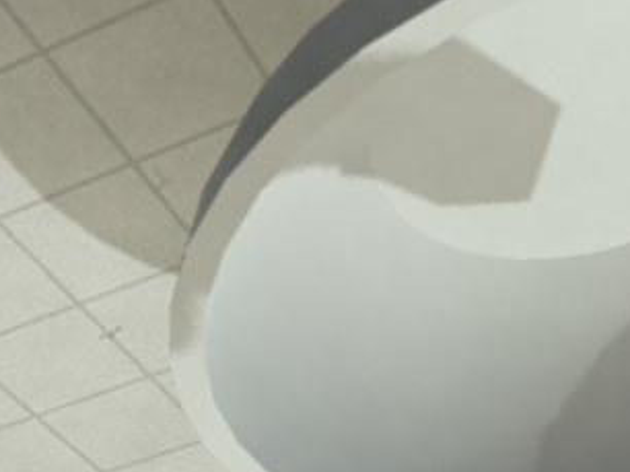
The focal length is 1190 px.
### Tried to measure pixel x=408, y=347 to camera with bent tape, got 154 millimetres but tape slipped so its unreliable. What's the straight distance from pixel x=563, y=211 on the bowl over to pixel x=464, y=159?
15 millimetres

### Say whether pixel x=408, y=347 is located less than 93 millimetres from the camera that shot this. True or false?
False

